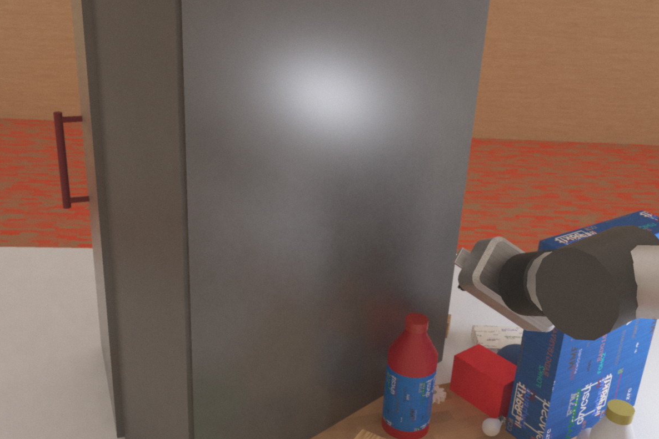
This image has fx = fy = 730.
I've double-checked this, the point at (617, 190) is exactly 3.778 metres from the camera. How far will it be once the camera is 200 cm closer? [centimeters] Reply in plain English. That would be 177.8 cm.
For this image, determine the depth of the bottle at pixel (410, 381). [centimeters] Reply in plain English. 93.4 cm.
